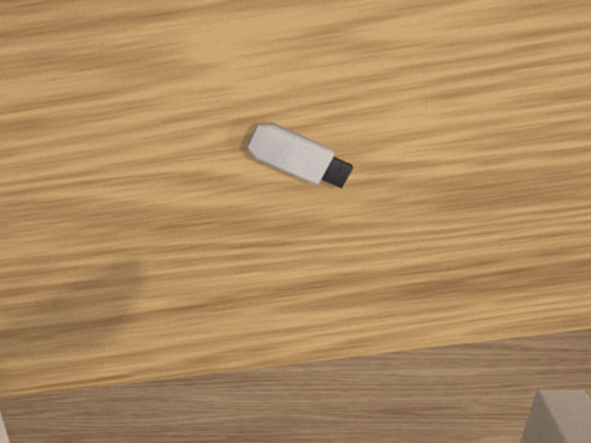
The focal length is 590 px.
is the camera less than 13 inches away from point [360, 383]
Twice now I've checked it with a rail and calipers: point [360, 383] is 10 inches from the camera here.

Yes

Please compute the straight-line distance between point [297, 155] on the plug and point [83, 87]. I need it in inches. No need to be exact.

3 inches

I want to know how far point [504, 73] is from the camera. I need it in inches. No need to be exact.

8 inches

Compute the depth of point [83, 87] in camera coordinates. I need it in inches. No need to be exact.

7 inches

